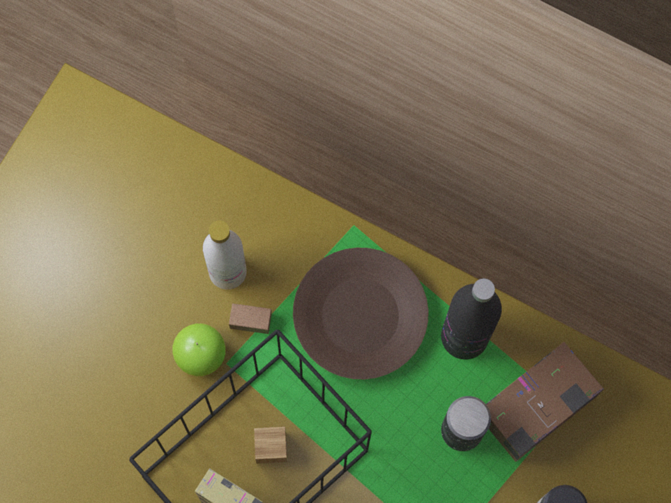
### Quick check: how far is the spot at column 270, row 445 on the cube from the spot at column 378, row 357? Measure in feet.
0.7 feet

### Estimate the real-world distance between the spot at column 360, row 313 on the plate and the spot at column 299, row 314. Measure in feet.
0.3 feet

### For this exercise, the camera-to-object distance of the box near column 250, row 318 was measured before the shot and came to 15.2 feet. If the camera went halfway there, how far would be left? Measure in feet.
7.6 feet

